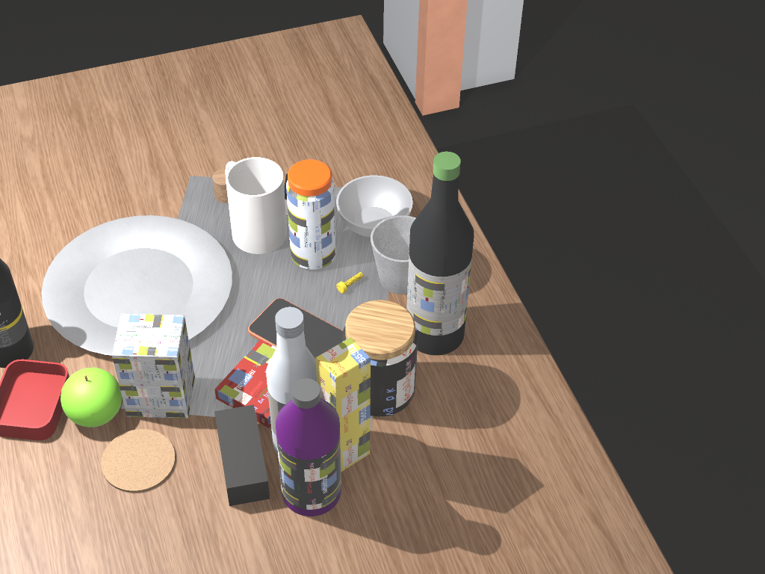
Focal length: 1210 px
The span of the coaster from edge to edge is 0.09 meters.
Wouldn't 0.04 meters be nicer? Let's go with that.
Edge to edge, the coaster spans 0.09 meters.
